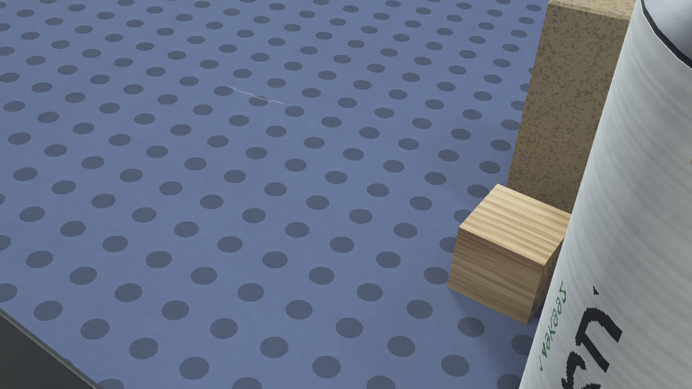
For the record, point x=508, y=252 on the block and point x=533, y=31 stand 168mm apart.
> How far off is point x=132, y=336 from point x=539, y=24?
227mm
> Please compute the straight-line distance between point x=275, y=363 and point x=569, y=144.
96mm
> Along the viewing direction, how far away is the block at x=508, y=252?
201mm
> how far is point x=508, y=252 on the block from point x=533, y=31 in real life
168mm
